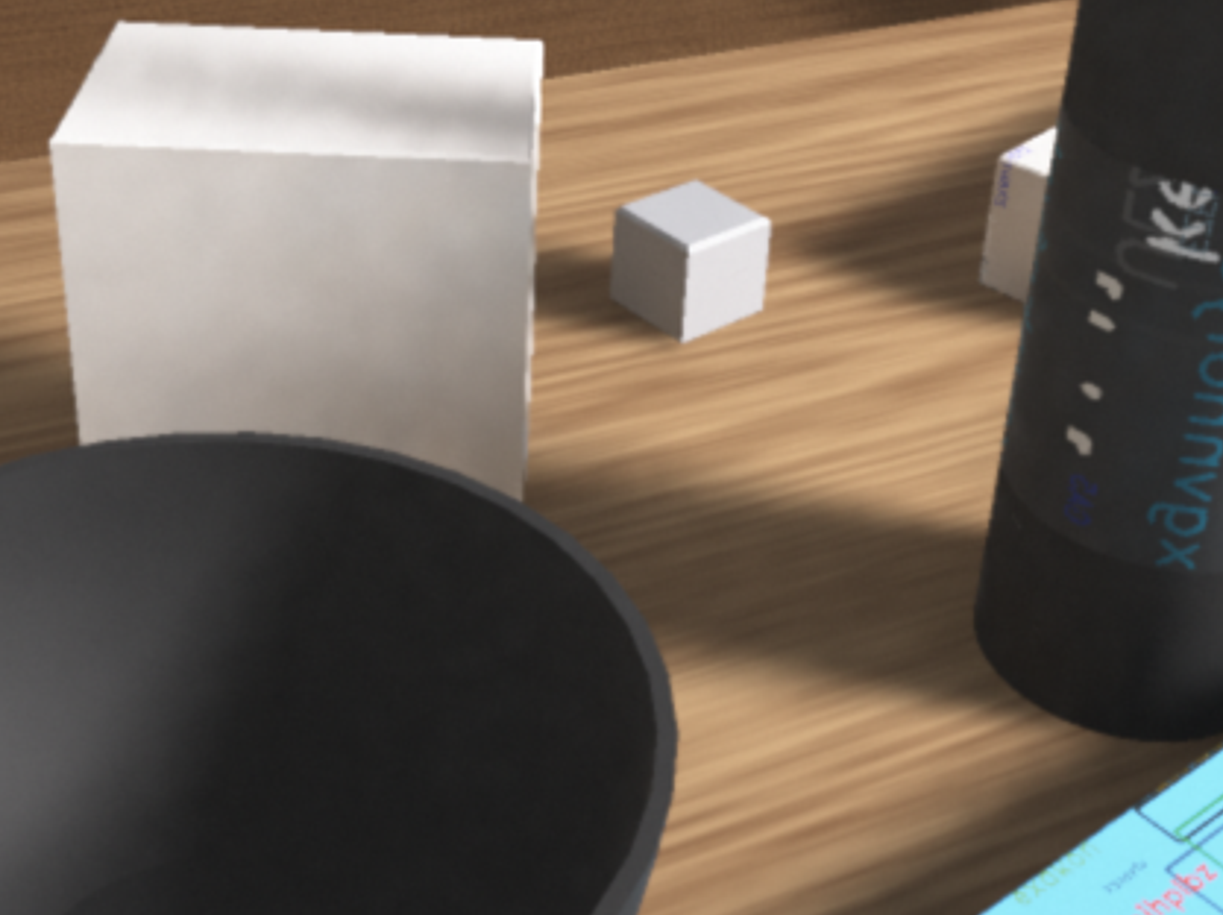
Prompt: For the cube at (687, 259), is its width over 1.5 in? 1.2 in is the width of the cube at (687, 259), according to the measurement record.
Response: no

